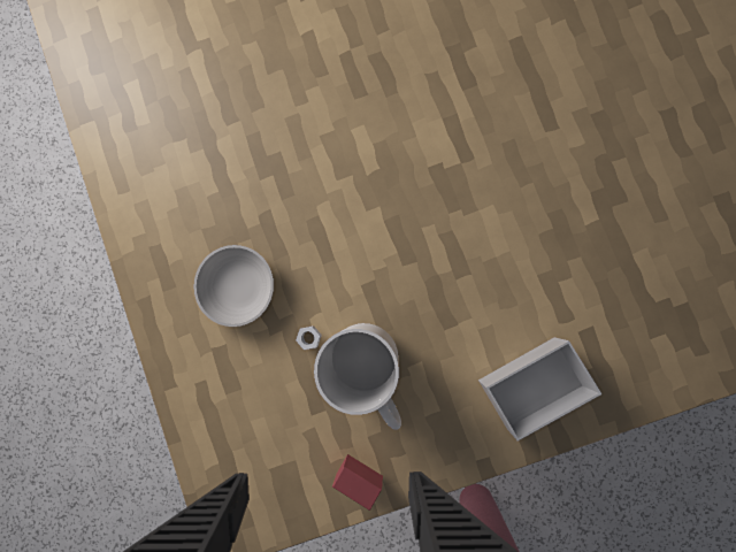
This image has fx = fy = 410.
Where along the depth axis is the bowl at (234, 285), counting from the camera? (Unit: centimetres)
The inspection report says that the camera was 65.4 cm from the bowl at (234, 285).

65.4 centimetres

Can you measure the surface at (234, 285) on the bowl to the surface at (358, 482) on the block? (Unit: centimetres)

approximately 35 centimetres

